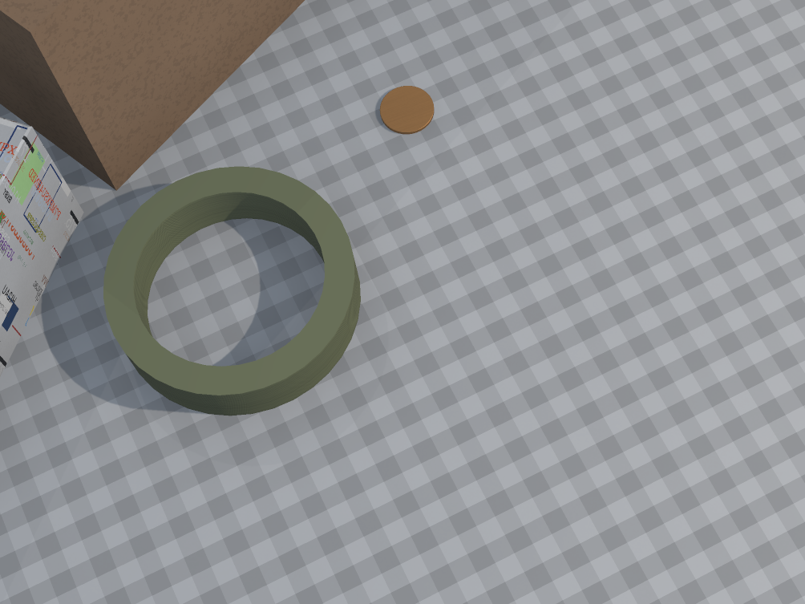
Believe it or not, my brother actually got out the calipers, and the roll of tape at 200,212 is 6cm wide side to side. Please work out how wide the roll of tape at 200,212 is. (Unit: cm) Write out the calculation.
Actual size = 6.0 cm (from the question)
Answer: 6.0 cm
